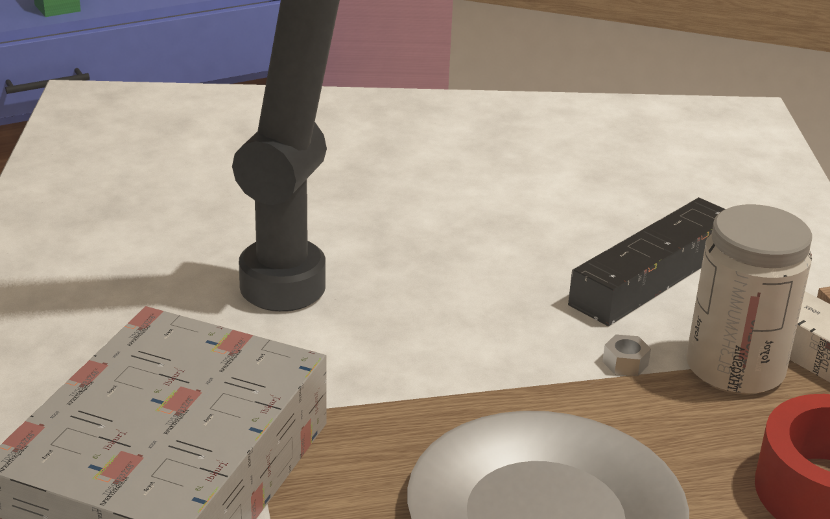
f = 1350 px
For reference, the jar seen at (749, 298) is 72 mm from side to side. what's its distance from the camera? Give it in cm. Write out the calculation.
Physical size ≈ 7.2 cm (as stated)
Opposite edges: (698, 288), (800, 310)
Size in the image = √((800 - 698)² + (310 - 288)²) = 104 px
Depth = focal length × physical size / size in the image = 1350 × 7.2 / 104 = 93.5 cm
